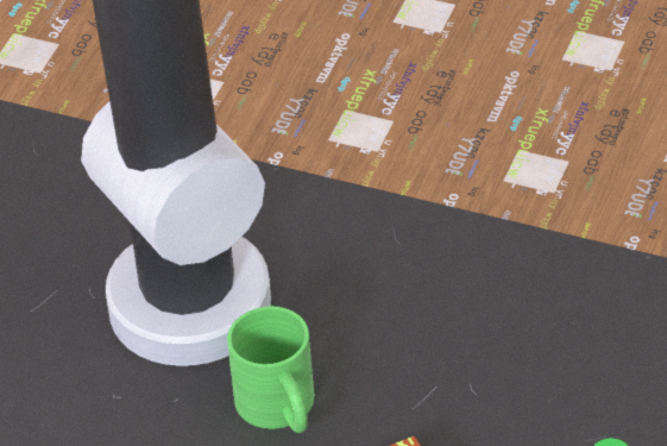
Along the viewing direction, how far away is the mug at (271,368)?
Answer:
2.34 m
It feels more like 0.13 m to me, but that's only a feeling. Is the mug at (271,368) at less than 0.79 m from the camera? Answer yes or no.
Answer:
no
